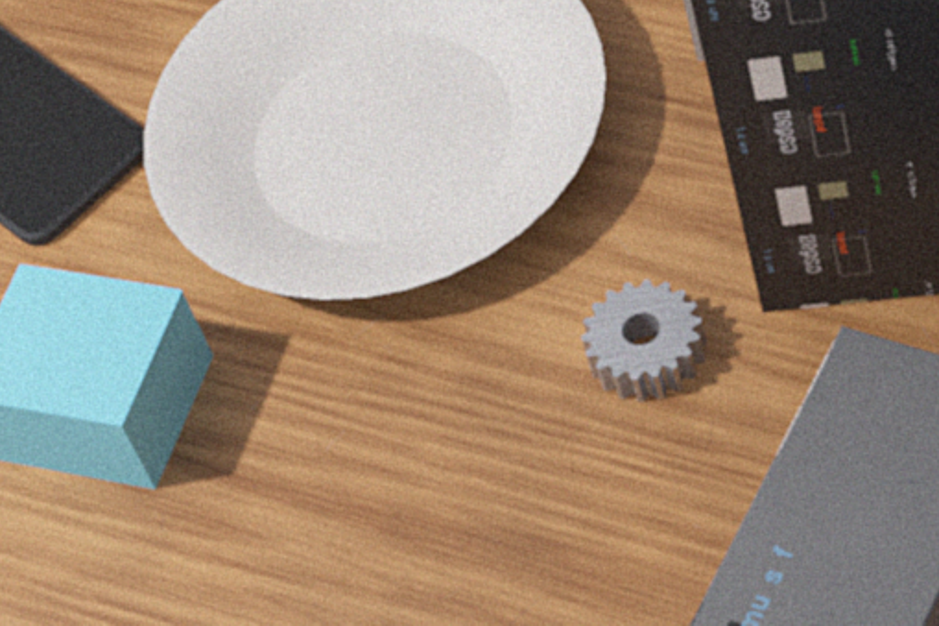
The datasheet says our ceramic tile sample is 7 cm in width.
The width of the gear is 4 cm.
